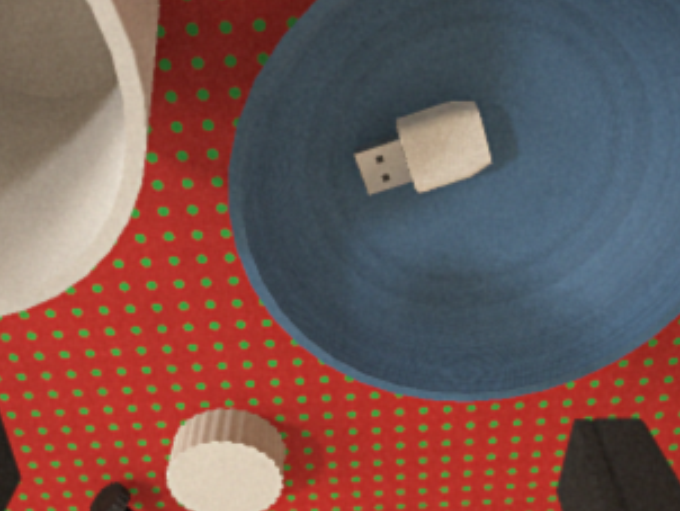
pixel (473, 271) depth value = 21cm
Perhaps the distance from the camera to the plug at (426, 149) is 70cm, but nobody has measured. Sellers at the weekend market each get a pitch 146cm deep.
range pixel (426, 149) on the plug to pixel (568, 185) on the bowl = 4cm
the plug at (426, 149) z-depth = 18cm
